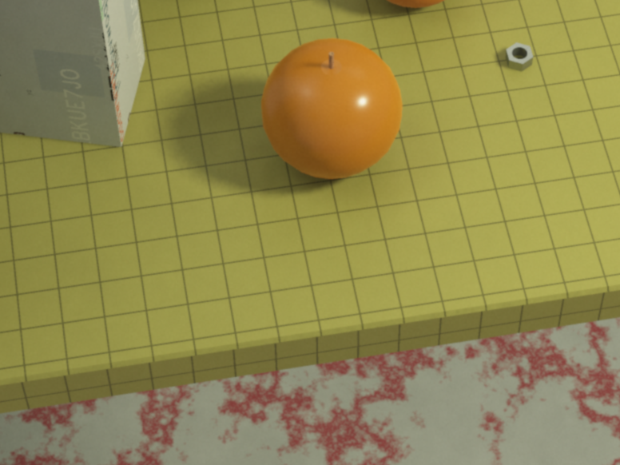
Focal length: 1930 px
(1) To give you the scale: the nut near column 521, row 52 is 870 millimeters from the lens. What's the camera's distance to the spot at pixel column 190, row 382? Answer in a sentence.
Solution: The camera sees the spot at pixel column 190, row 382 at a depth of 804 millimeters.
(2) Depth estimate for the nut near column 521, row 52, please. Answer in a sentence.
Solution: The camera depth at the nut near column 521, row 52 is 870 millimeters.
